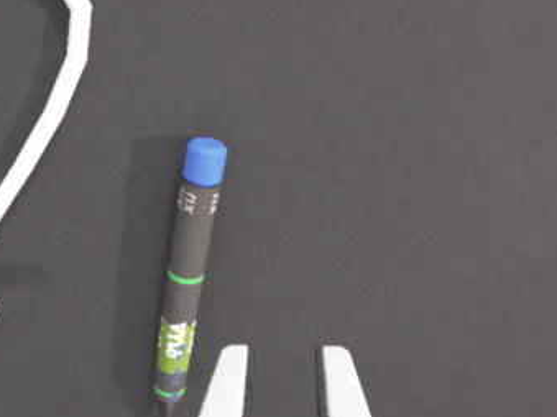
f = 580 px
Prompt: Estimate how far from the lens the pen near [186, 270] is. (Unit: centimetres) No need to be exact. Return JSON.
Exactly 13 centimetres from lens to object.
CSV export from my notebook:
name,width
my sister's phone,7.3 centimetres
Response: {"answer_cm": 13}

